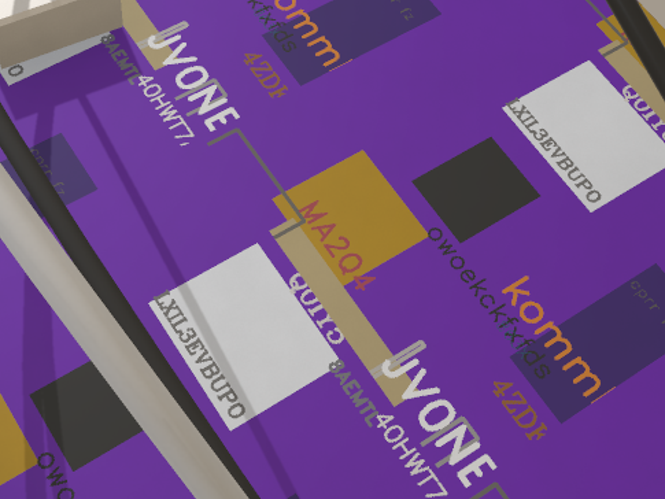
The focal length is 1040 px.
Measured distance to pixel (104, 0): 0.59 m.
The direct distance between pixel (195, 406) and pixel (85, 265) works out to 0.046 m.
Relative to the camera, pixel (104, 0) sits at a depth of 0.59 m.
